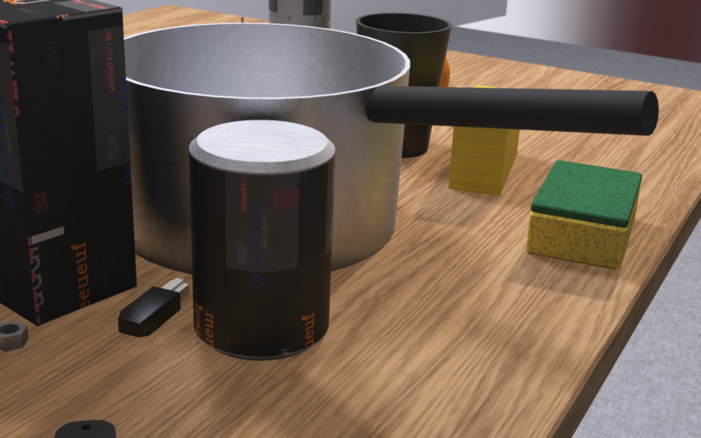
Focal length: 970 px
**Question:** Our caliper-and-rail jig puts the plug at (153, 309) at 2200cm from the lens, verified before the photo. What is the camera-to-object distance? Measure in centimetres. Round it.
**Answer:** I think there's been a mix-up: it looks like 53cm, not 2200cm.

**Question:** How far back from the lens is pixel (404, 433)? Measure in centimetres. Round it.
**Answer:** 45cm

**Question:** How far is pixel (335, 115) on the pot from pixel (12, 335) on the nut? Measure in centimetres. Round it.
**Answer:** 21cm

